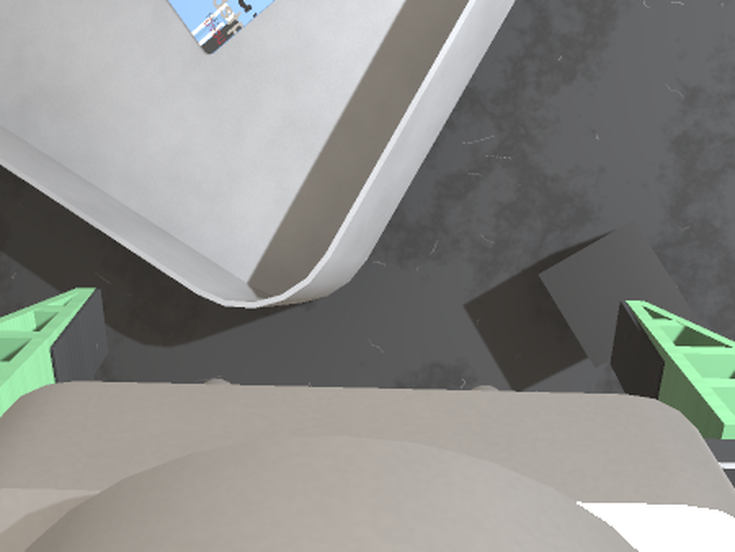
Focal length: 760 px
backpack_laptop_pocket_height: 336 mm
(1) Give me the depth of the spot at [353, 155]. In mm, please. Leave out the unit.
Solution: 343
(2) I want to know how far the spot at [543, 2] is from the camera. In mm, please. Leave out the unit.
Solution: 325
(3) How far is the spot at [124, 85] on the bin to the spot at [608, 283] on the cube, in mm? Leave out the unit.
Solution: 246
